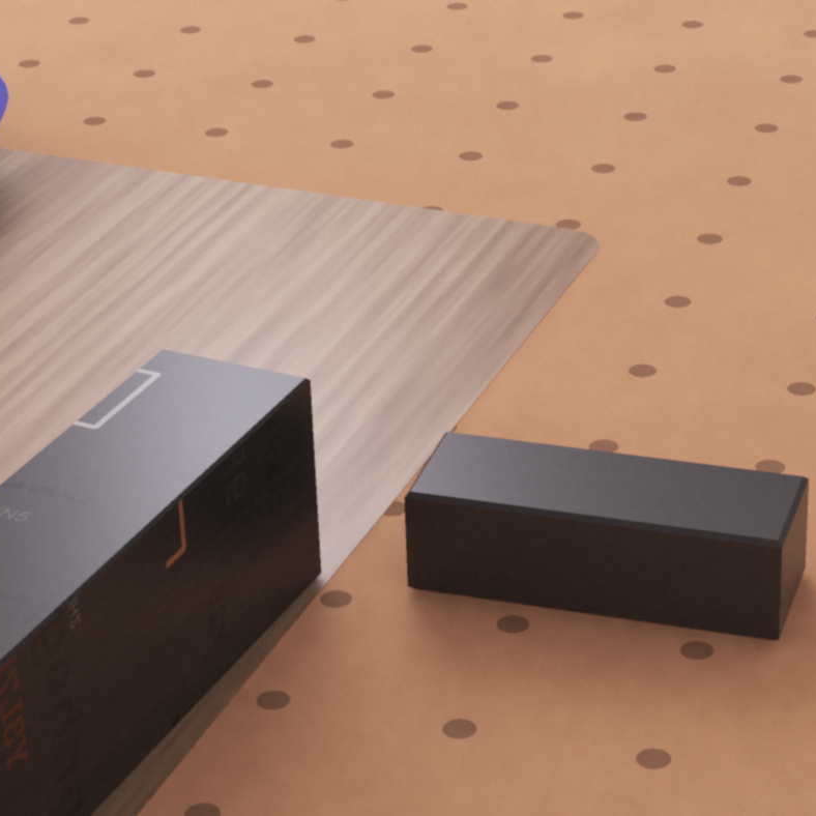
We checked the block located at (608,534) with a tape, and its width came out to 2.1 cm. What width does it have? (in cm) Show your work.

Physical span = 2.1 cm (as stated)
No estimate is needed, so the answer is 2.1 cm.
